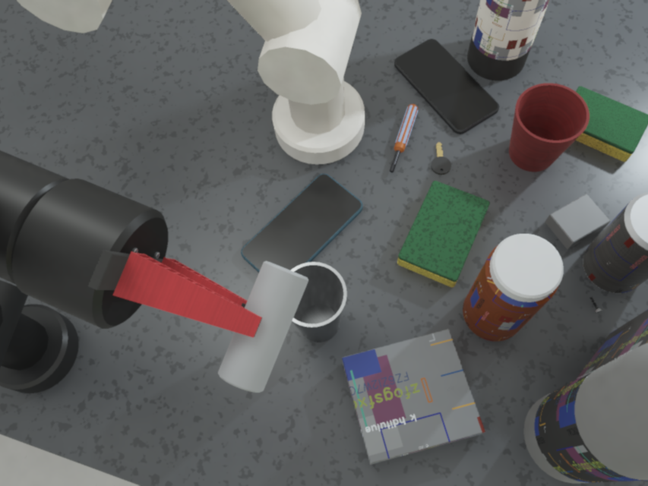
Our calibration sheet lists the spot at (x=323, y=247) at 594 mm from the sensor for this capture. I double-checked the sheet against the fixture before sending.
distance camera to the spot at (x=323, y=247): 594 mm
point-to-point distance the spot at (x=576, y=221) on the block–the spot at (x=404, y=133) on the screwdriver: 195 mm
